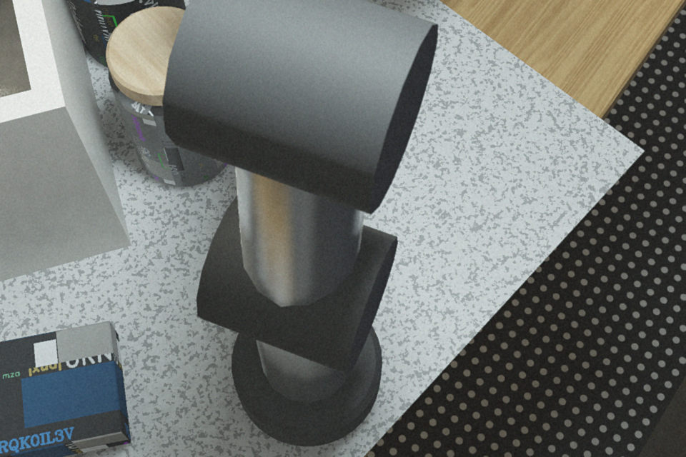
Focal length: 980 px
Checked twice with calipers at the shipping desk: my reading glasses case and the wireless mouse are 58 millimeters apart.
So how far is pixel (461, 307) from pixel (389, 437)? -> 874 millimeters
